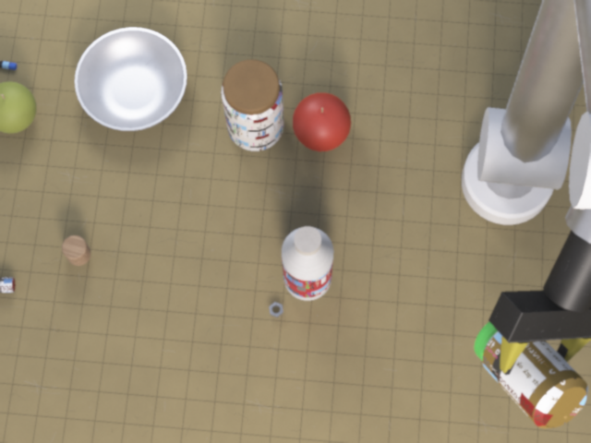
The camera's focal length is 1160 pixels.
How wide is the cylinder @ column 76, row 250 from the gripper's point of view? 3 cm
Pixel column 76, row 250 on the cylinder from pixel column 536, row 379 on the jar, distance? 59.7 cm
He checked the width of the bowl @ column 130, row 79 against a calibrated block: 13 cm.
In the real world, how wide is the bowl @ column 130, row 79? 13 cm
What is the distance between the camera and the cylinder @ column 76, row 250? 130.2 cm
